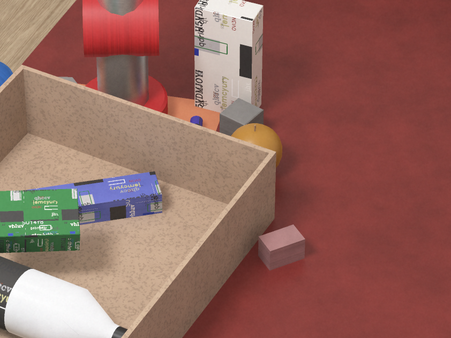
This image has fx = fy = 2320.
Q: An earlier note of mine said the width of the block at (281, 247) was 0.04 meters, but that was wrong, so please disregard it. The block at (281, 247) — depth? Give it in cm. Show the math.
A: Physical size ~ 4.7 cm
Edge pixels: (275, 230), (287, 263)
Apparent size = sqrt((287 - 275)**2 + (263 - 230)**2) = 35 px
Distance = focal length * physical size / apparent size = 2320 * 4.7 / 35 = 311.5 cm
